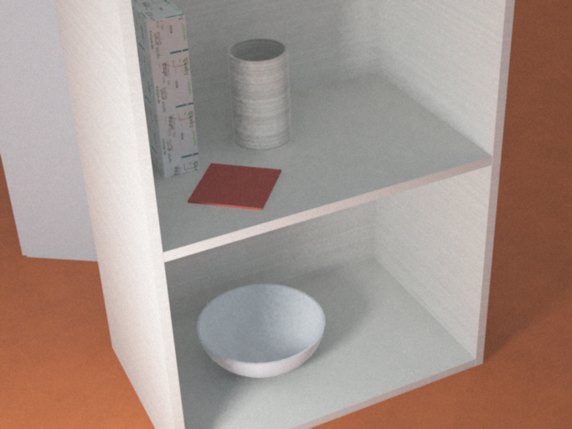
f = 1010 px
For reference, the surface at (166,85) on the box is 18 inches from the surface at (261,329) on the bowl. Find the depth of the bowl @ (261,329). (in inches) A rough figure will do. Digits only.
58
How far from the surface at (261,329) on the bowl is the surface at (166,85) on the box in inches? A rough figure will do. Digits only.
18
